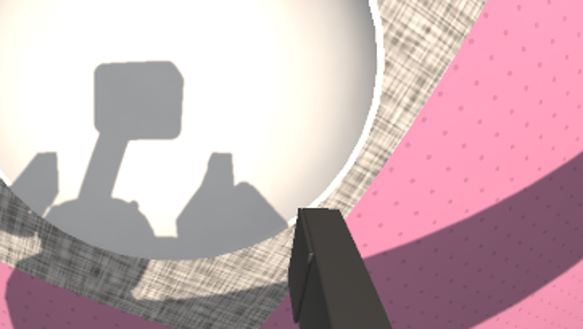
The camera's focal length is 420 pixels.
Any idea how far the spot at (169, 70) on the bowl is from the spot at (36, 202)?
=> 9.2 cm
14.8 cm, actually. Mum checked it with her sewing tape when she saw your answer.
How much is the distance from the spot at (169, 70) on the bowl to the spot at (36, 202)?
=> 14.8 cm
